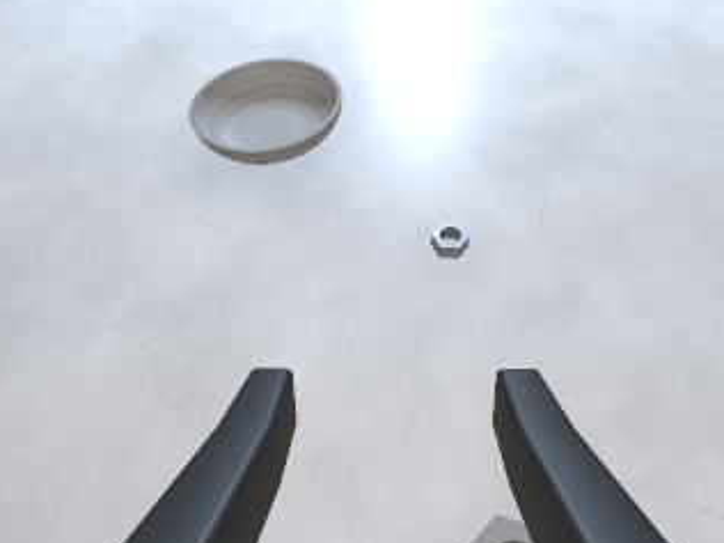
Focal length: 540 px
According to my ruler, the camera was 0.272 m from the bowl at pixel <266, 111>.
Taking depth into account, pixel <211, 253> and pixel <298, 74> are 0.107 m apart.
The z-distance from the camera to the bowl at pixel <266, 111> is 0.272 m.
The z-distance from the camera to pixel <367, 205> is 0.232 m.
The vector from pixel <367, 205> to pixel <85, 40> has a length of 0.23 m.
